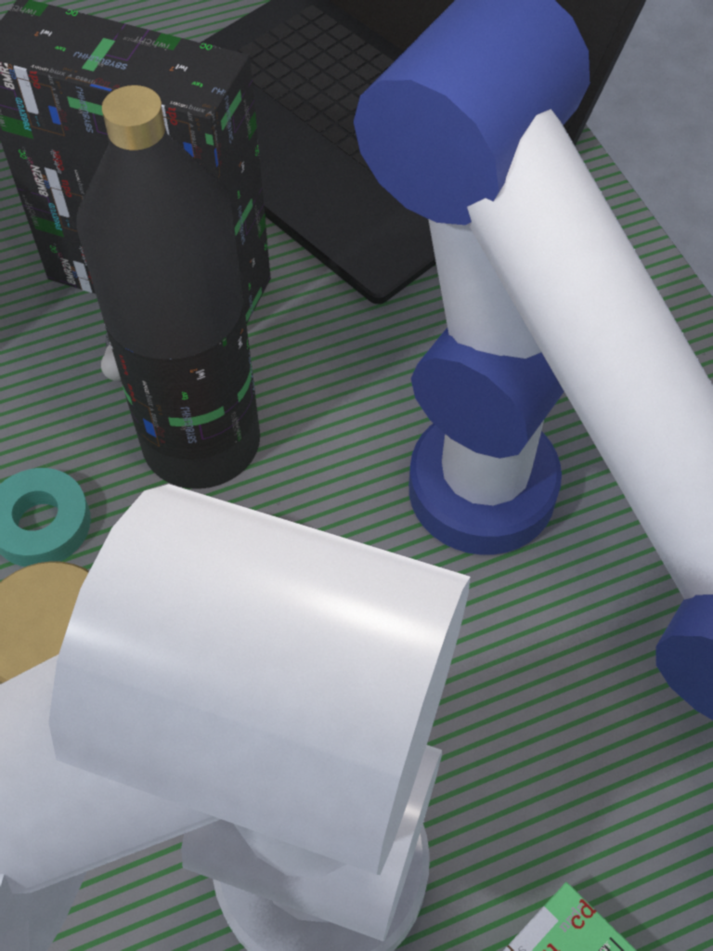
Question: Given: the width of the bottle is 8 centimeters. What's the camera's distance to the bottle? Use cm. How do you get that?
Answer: Actual span ~ 8.0 cm (your figure)
Opposite edges: (99, 307), (238, 266)
Span in pixels = sqrt((238 - 99)**2 + (307 - 266)**2) = 145 px
Focal length ~ 1160 px
Distance from the camera = focal length * actual span / span in pixels = 1160 * 8.0 / 145 = 64.0 cm
